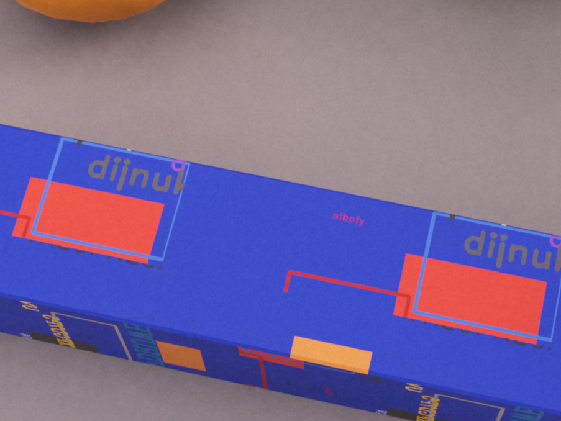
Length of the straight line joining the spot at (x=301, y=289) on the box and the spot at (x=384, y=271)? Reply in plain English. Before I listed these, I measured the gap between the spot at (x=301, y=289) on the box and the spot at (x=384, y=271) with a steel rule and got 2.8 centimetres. 2.8 centimetres
